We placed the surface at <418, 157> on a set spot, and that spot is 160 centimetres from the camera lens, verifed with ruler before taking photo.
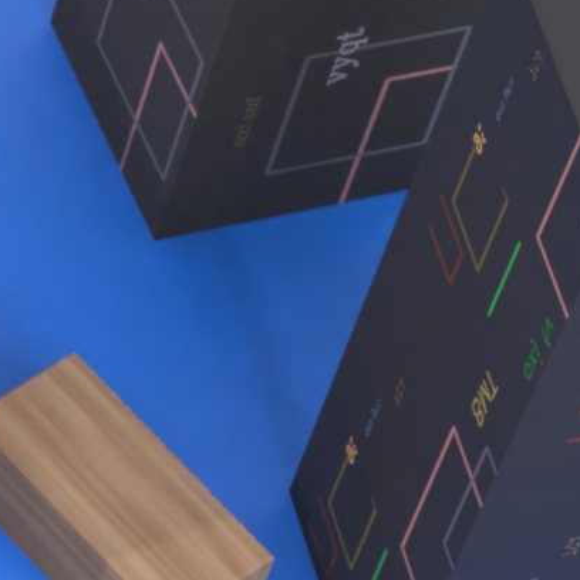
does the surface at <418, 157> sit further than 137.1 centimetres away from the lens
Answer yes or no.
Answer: yes
